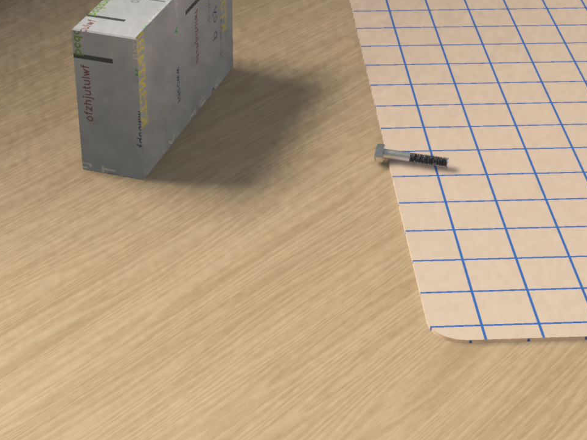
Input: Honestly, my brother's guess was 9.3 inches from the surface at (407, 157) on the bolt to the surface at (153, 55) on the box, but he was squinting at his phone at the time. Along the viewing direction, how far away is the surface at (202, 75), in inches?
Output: 34.6 inches.
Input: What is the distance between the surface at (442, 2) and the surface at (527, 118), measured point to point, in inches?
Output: 7.1 inches.
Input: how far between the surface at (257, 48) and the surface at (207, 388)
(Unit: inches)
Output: 14.3 inches.
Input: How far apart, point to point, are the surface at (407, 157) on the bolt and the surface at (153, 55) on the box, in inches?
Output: 6.3 inches.
